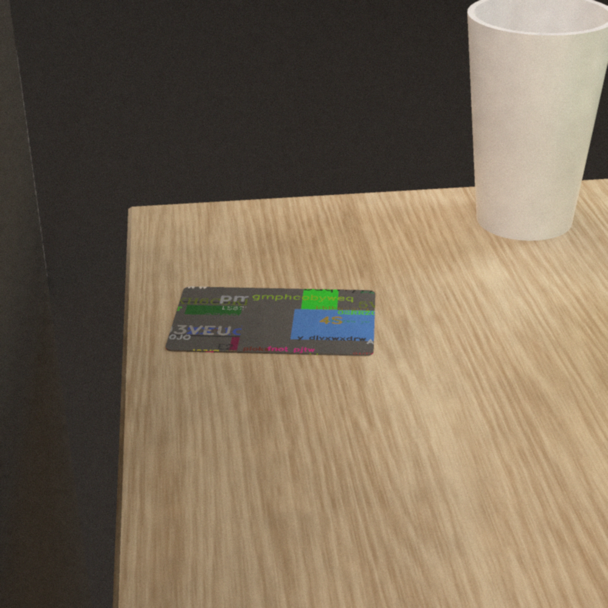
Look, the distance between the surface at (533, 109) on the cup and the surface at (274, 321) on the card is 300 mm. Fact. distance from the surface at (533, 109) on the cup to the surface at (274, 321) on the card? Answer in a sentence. The segment joining the surface at (533, 109) on the cup and the surface at (274, 321) on the card has a length of 300 mm.
